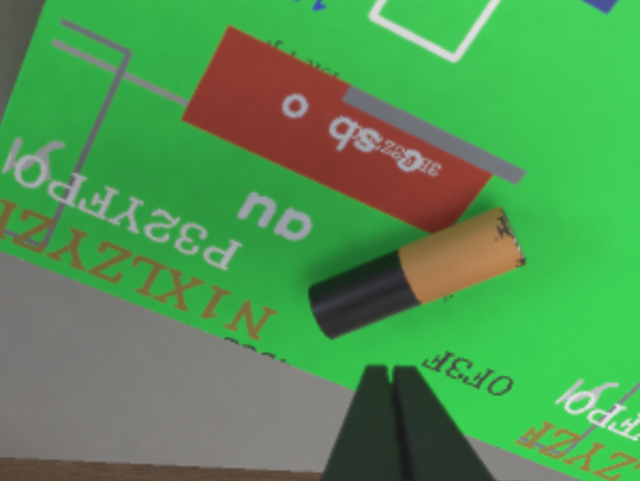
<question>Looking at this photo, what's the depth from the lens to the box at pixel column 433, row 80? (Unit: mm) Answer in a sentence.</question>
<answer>Measured from the camera, the box at pixel column 433, row 80 is 162 mm away.</answer>
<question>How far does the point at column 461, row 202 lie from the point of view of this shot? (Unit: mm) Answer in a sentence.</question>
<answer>Relative to the camera, the point at column 461, row 202 sits at a depth of 181 mm.</answer>
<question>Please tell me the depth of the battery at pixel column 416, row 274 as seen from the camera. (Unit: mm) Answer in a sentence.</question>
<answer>The camera is separated from the battery at pixel column 416, row 274 by 177 mm.</answer>
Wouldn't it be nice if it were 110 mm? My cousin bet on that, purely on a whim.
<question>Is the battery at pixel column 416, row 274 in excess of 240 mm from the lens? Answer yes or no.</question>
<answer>no</answer>
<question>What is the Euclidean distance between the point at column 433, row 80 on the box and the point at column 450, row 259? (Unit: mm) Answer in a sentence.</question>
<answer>Between the point at column 433, row 80 on the box and the point at column 450, row 259, the distance is 41 mm.</answer>
